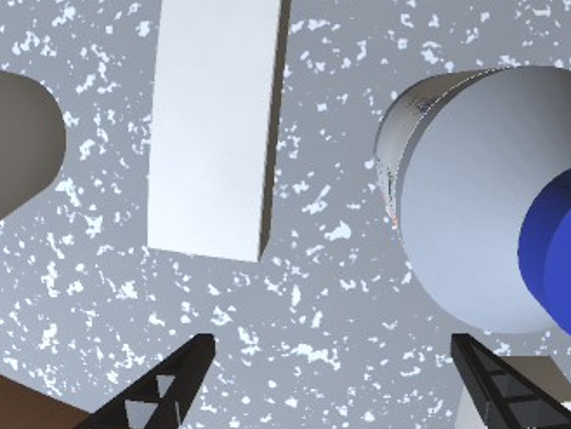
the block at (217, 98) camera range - 174 mm
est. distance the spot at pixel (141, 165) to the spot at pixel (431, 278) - 144 mm
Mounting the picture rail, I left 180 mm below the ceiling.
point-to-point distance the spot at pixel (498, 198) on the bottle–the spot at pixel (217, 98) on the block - 110 mm
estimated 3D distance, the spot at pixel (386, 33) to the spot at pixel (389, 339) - 132 mm
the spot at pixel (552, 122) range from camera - 92 mm
